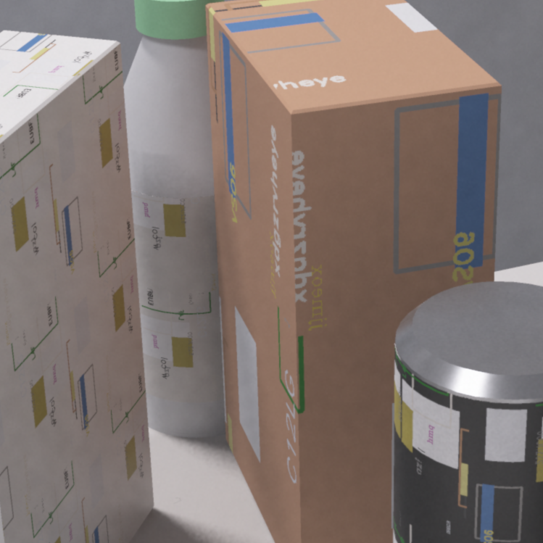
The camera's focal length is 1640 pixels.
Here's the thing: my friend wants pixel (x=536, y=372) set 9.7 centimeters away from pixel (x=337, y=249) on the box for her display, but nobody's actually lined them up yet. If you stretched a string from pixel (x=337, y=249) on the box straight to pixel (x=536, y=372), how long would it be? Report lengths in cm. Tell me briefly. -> Straight line: 9.8 cm.
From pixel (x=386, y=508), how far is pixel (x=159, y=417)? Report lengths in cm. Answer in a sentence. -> They're about 12 cm apart.
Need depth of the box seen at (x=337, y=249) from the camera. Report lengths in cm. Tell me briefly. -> Maybe 45.9 cm.
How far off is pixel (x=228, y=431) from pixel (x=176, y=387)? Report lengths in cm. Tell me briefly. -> Just about 2.4 cm.
